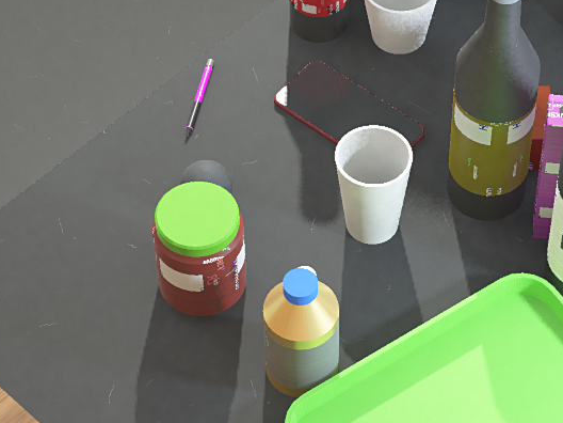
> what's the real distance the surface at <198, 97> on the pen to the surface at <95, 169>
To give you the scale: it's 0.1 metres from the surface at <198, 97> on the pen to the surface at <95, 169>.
The stated value is 0.1 metres.
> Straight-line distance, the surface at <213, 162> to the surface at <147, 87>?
0.85 metres
